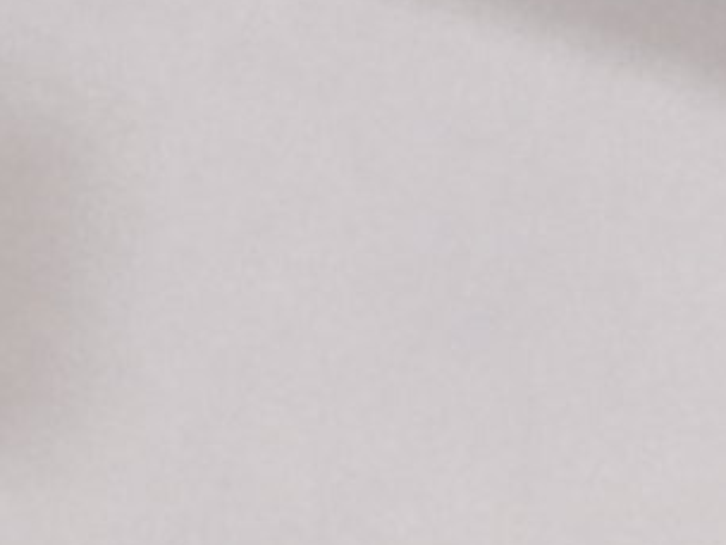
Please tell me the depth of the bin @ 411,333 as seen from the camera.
5.9 inches.
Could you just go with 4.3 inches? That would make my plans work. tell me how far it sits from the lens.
5.9 inches.
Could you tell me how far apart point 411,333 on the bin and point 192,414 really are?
1.2 inches.
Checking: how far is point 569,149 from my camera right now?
5.6 inches.
